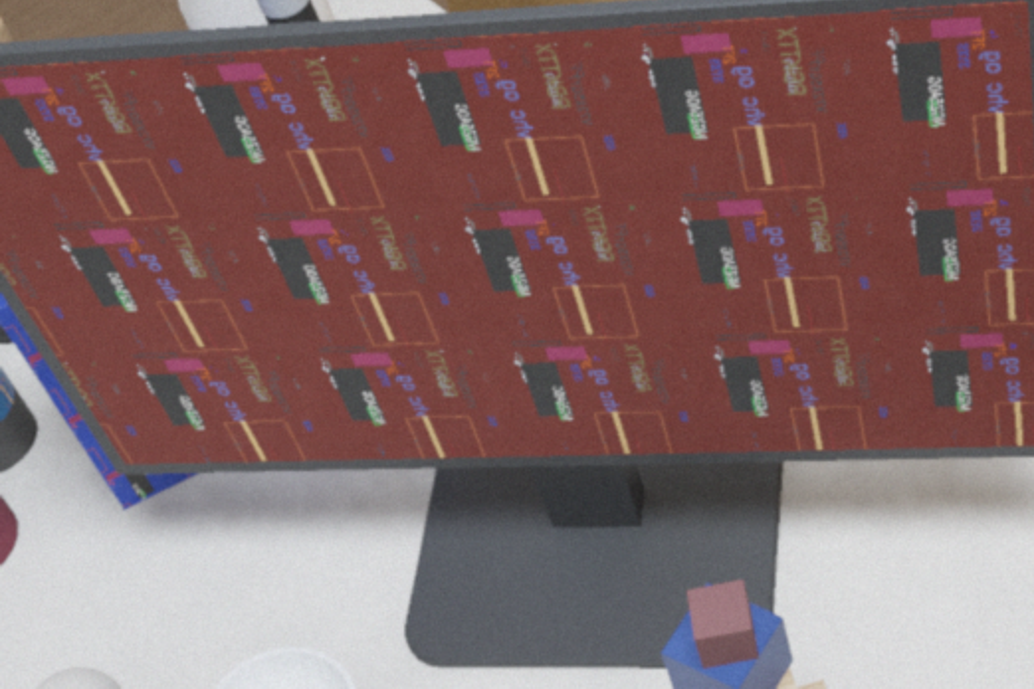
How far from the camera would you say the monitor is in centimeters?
99 centimetres
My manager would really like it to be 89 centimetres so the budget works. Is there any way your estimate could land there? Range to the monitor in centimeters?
99 centimetres
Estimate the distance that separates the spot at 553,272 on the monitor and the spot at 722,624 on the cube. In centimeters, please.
20 centimetres
